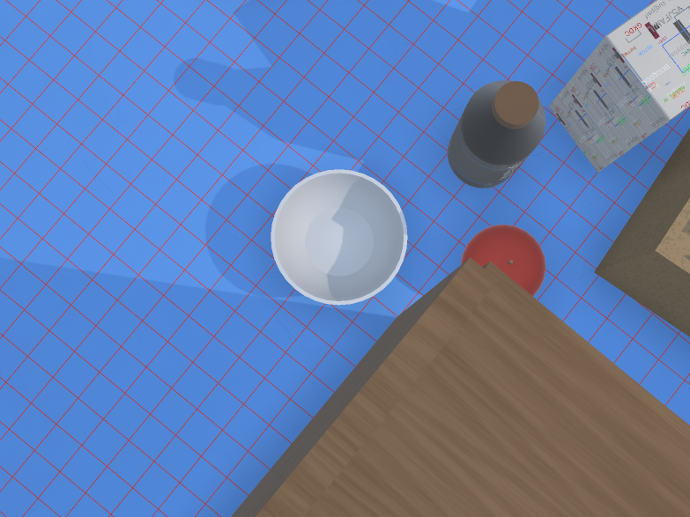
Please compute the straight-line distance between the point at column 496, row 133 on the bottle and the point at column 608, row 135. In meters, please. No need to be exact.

0.12 m.

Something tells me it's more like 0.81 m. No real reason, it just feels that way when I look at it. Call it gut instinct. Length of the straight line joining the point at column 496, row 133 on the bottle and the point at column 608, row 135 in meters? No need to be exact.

0.12 m.

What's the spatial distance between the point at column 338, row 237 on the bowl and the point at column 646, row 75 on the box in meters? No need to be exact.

0.29 m.

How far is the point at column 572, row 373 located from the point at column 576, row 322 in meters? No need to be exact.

0.51 m.

